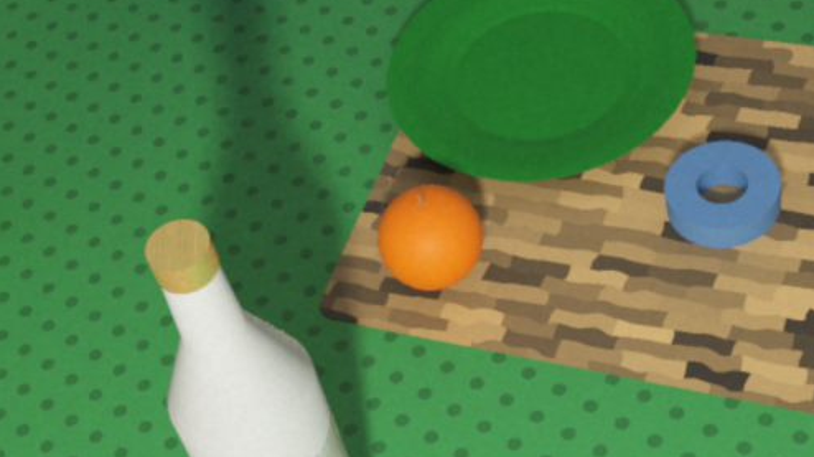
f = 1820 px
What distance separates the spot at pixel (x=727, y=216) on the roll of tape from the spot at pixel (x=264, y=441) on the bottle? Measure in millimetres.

381 mm.

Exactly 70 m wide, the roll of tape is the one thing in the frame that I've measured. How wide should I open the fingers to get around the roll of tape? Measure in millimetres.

About 70 mm, going by the photo. Is 70 m a typo?

